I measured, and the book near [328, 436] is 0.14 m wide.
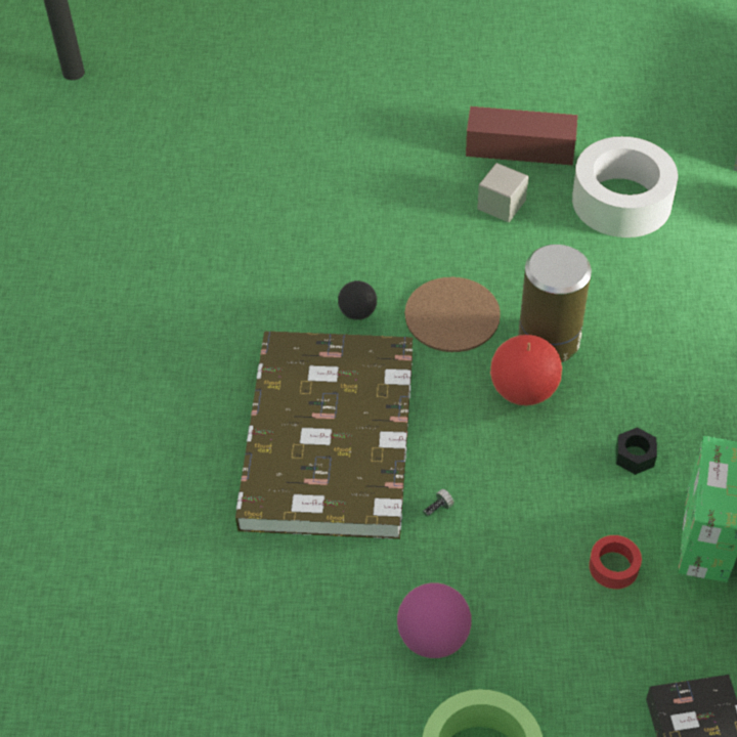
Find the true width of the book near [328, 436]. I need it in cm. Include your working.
True size = 14.0 cm (from the question)
So the width is 14.0 cm.
